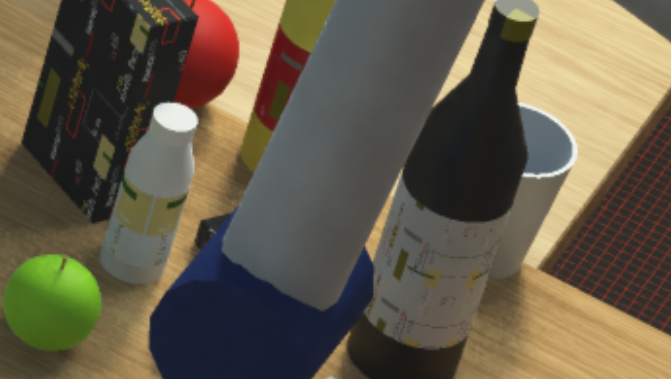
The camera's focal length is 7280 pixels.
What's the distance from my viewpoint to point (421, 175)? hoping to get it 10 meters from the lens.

It's 4.77 meters away.

